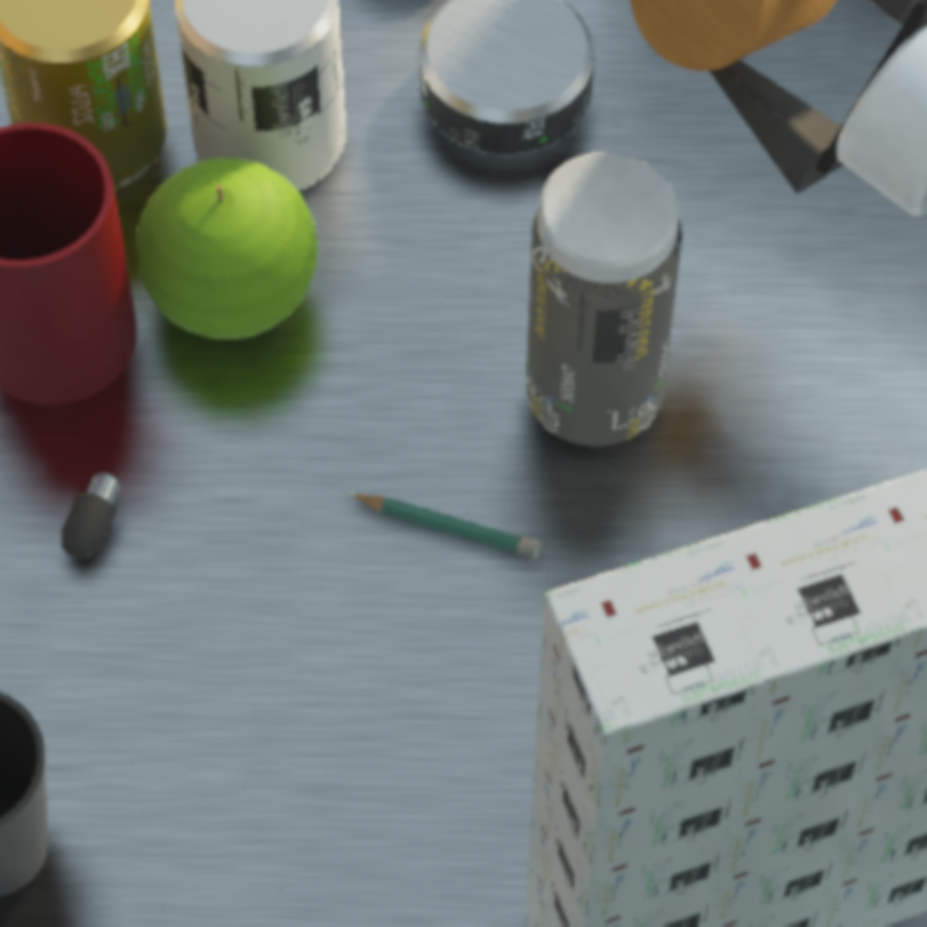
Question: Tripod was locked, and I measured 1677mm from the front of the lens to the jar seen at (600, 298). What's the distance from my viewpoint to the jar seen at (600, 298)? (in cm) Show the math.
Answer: Depth = 167.7 cm (as stated)
No estimate is needed, so the answer is 167.7 cm.
